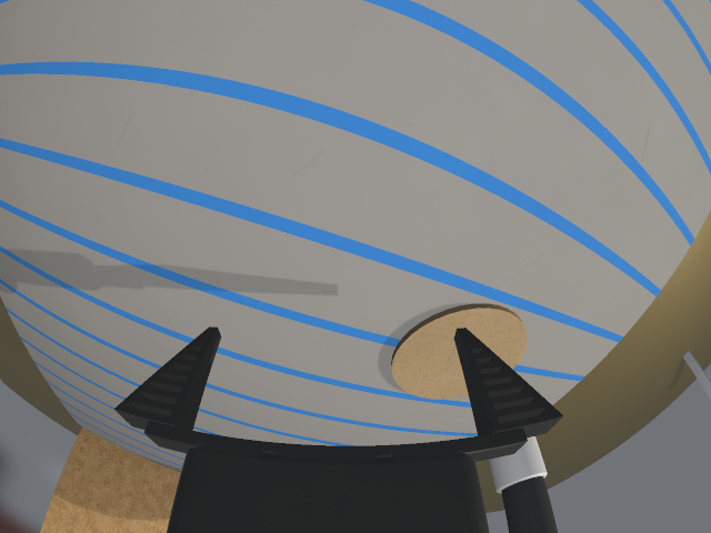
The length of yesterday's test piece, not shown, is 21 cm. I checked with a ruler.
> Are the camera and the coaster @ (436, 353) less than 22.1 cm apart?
yes
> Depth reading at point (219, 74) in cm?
9.6 cm
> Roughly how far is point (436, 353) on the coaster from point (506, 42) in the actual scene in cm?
16.7 cm
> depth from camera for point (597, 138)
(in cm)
10.4 cm
